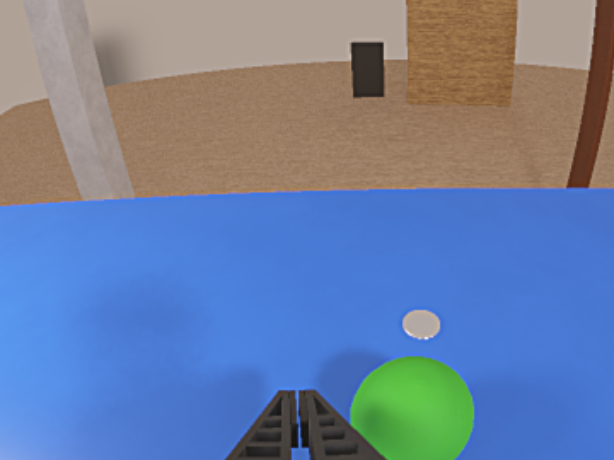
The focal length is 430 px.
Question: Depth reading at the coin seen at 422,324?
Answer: The depth of the coin seen at 422,324 is 256 mm.

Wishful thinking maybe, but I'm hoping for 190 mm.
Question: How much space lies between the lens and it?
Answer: The range from the camera to the coin seen at 422,324 is 256 mm.

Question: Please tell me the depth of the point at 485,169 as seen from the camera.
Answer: Along the camera's viewing axis, the point at 485,169 is 2202 mm out.

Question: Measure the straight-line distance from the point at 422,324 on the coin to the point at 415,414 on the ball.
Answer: The direct distance between the point at 422,324 on the coin and the point at 415,414 on the ball works out to 109 mm.

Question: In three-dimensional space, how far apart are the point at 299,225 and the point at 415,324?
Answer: From the point at 299,225 to the point at 415,324 it is 140 mm.

